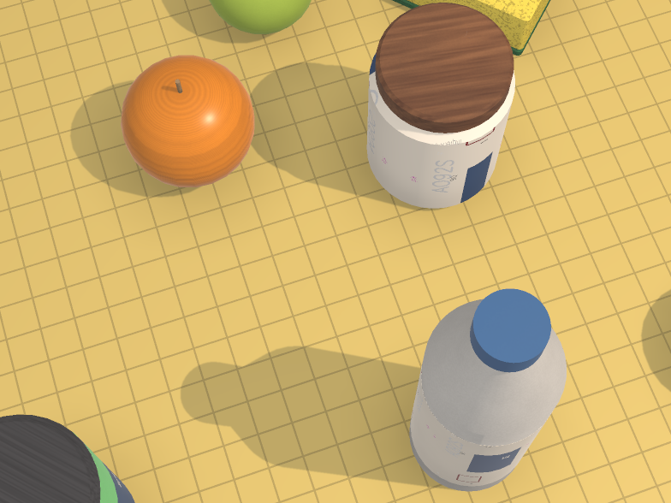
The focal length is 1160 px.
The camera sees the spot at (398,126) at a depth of 0.585 meters.
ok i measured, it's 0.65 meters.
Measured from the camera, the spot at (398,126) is 0.65 meters away.
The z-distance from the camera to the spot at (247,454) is 0.678 meters.
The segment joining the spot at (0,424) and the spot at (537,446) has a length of 0.304 meters.
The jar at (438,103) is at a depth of 0.632 meters.
